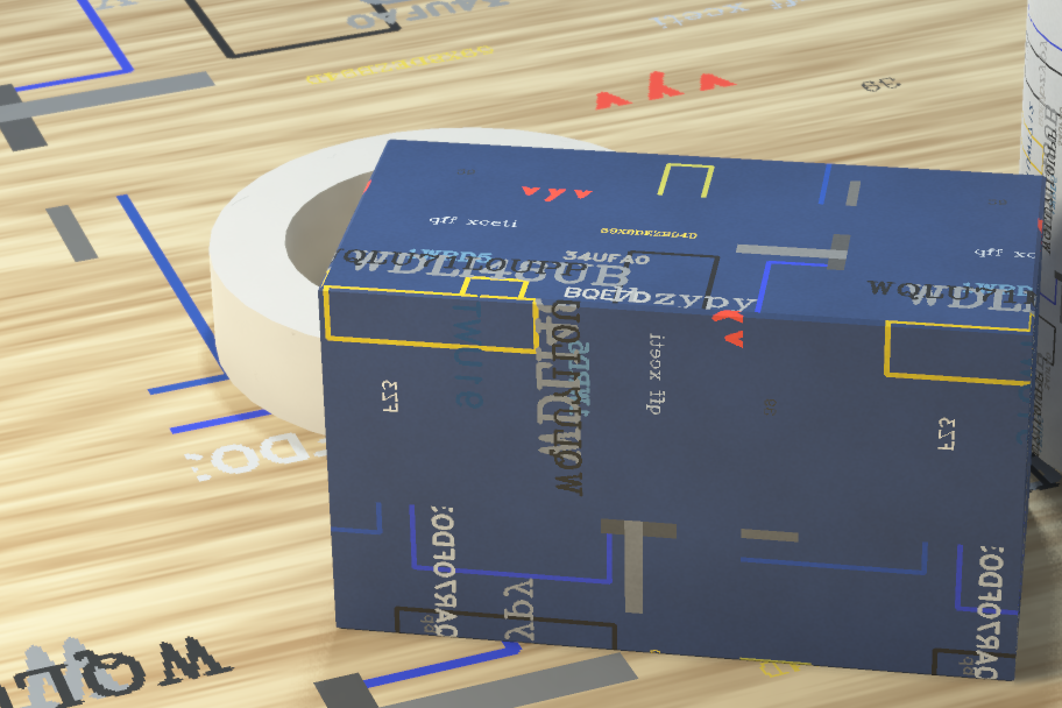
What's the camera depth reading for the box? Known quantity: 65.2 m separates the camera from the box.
It looks closer to 65.2 centimetres, so I'd double-check that 65.2 m.

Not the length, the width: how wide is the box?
13.3 centimetres

